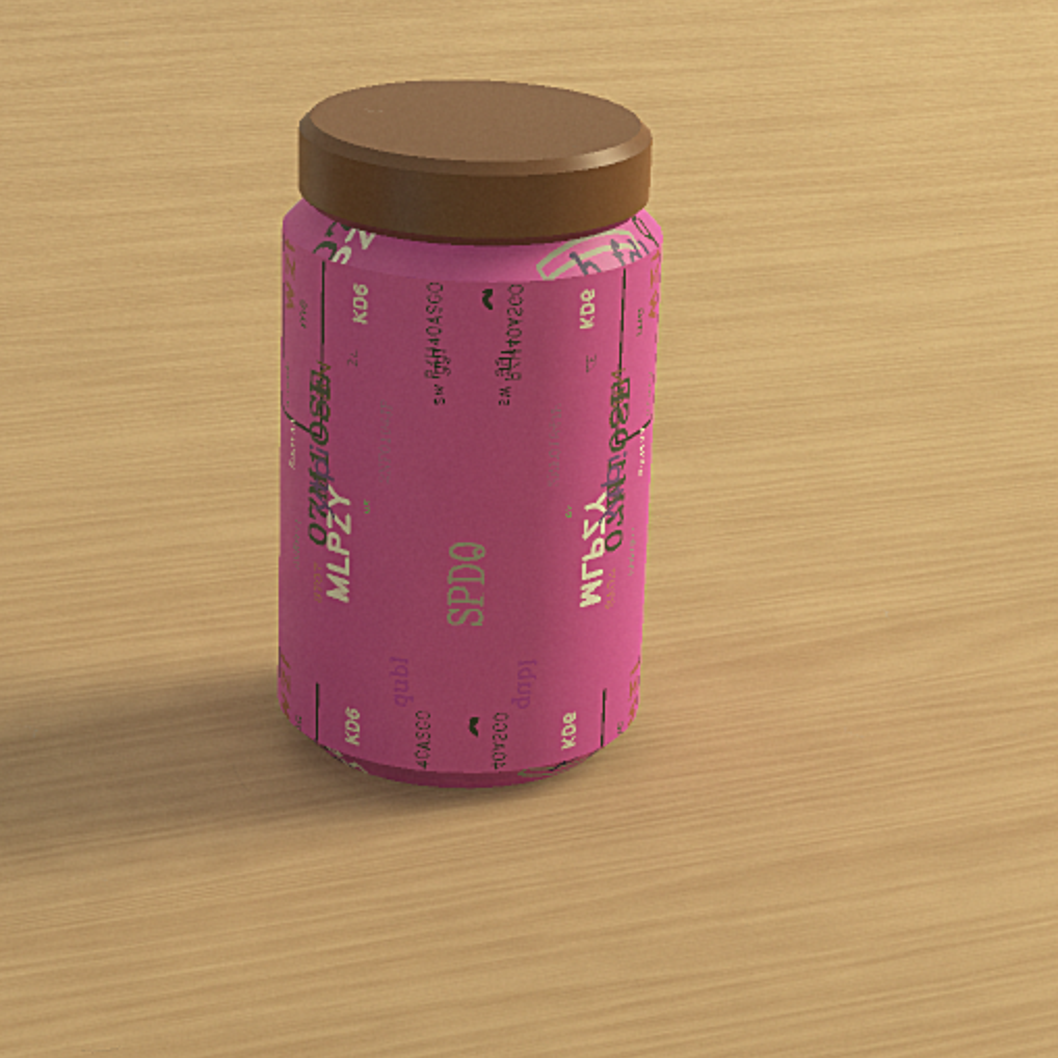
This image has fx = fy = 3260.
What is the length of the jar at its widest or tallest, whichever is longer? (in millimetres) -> 131 millimetres
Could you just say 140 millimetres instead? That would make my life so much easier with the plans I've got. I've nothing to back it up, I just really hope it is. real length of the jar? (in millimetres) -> 131 millimetres
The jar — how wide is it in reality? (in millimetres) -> 67 millimetres
